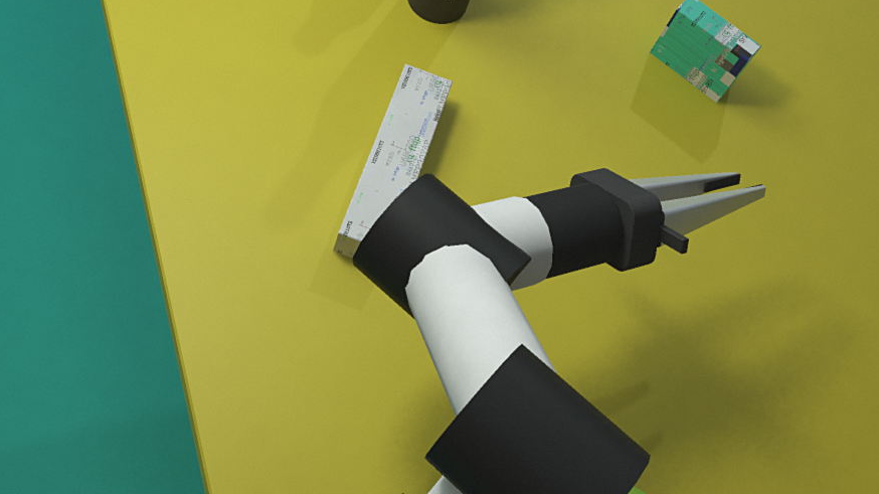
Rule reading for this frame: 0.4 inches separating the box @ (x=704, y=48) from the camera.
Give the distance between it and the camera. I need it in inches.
0.4 inches can't be right. It looks like about 43.3 inches.
